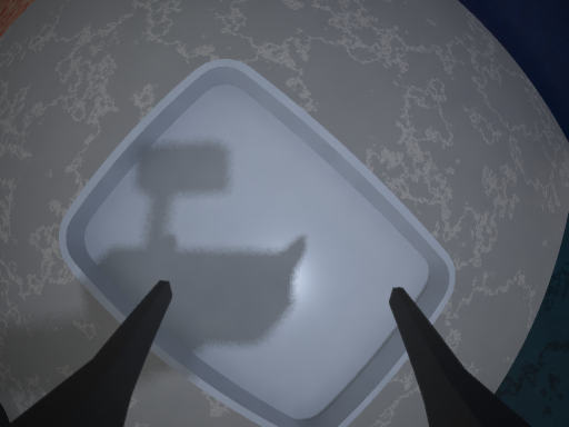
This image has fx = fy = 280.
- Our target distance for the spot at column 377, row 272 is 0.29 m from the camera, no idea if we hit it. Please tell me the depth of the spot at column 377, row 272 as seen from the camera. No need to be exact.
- 0.21 m.
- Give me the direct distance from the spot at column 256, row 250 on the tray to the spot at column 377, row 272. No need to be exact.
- 0.1 m.
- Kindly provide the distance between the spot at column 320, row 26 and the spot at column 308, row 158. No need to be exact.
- 0.14 m.
